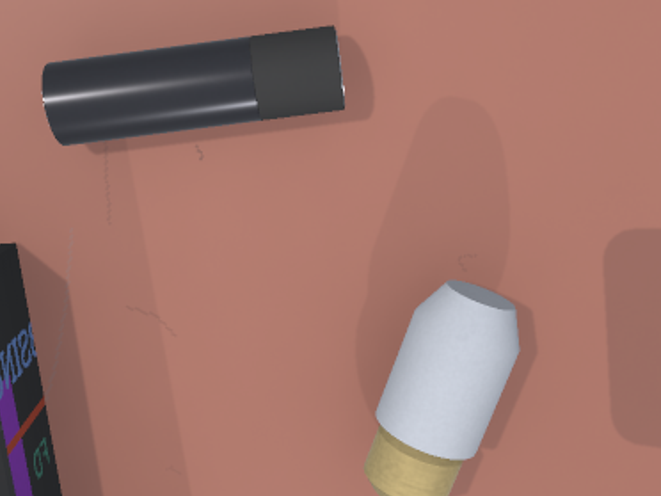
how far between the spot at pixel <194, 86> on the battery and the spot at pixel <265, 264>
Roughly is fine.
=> 4 centimetres
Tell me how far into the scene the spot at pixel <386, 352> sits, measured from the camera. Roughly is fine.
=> 18 centimetres
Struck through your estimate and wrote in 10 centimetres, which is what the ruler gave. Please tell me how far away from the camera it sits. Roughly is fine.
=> 10 centimetres
